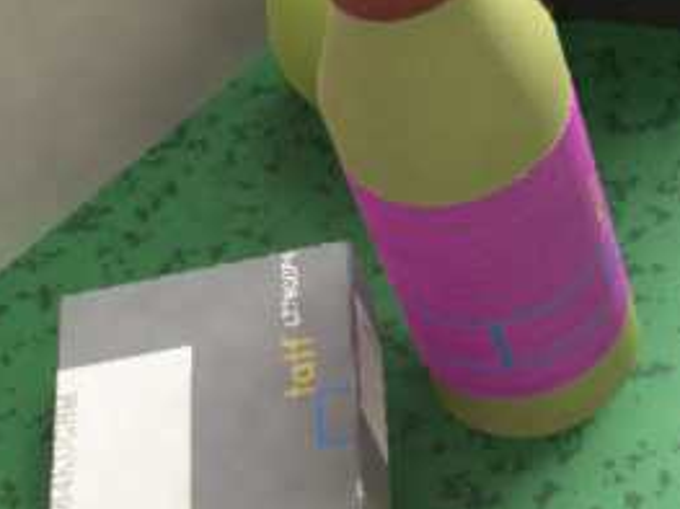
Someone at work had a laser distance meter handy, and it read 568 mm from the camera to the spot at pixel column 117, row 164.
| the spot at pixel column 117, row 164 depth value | 568 mm |
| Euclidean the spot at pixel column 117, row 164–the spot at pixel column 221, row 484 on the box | 123 mm |
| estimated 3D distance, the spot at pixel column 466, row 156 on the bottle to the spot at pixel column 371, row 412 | 84 mm |
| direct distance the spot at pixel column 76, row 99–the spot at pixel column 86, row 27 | 19 mm |
